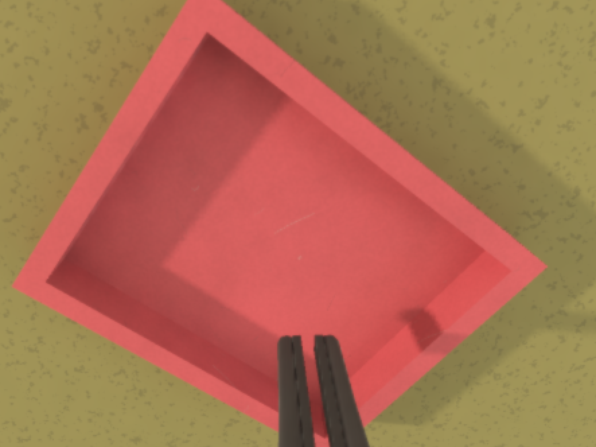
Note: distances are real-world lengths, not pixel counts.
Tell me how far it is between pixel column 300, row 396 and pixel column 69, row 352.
Pixel column 300, row 396 and pixel column 69, row 352 are 7.3 cm apart.
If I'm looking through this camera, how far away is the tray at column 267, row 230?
The z-distance from the camera to the tray at column 267, row 230 is 10.9 cm.
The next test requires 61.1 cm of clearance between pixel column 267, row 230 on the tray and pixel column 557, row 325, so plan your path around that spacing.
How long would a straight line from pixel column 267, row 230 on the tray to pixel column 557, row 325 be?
Between pixel column 267, row 230 on the tray and pixel column 557, row 325, the distance is 8.5 cm.
